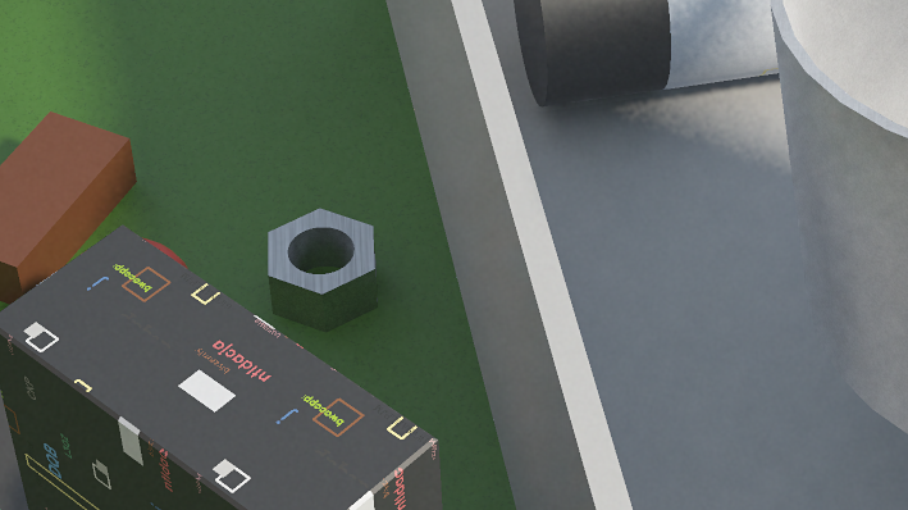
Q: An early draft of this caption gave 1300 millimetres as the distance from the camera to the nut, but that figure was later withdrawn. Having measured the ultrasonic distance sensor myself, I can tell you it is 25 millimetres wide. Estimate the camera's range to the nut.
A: 794 millimetres
